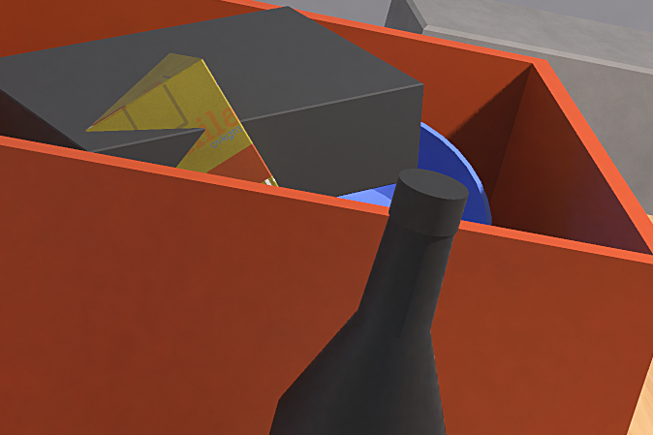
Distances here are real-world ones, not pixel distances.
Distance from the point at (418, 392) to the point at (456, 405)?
My estimate is 22.1 cm.
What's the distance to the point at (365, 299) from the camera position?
Depth: 112.7 cm.
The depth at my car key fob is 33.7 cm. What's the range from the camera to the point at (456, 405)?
Looks like 134.6 cm.
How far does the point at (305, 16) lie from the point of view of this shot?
Depth: 150.1 cm.
